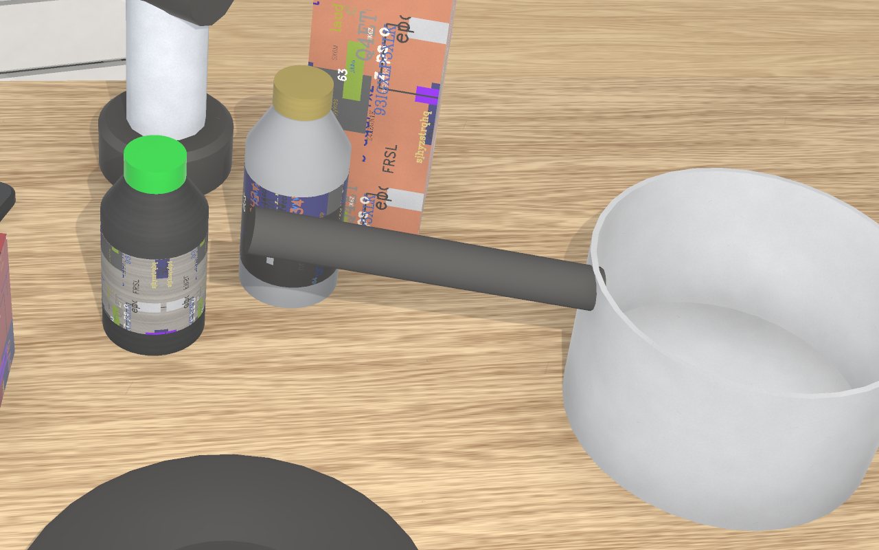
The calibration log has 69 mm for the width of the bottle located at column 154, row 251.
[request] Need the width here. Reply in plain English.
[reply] The width of the bottle located at column 154, row 251 is 69 mm.
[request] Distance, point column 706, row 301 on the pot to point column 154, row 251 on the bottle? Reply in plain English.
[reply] Straight-line distance, point column 706, row 301 on the pot to point column 154, row 251 on the bottle: 419 mm.
